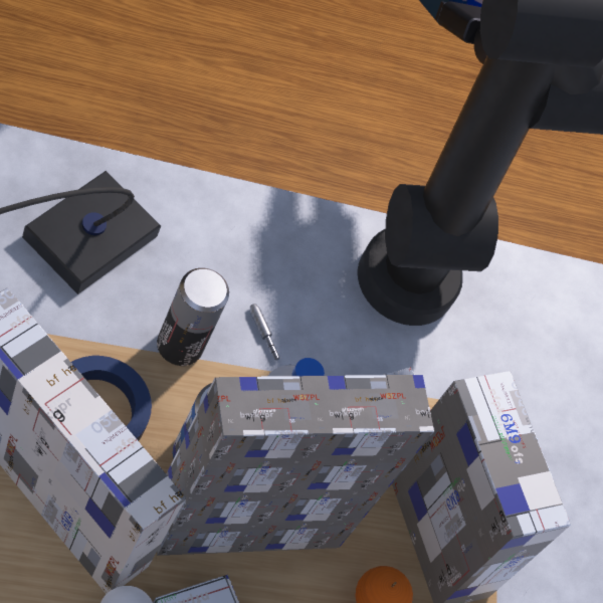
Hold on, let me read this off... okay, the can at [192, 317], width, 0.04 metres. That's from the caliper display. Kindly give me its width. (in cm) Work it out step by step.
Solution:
True size ≈ 4.0 cm (given)
No estimate is needed, so the answer is 4.0 cm.
